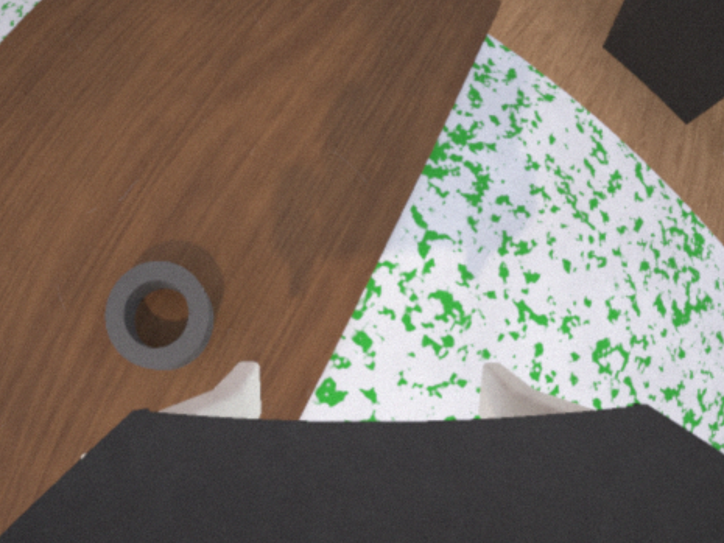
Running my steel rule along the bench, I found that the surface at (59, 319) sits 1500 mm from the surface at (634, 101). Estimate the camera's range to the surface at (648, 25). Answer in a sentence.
The distance from the camera to the surface at (648, 25) is 1058 mm.

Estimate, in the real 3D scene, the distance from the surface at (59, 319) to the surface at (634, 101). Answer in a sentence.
The distance from the surface at (59, 319) to the surface at (634, 101) is 1500 mm.

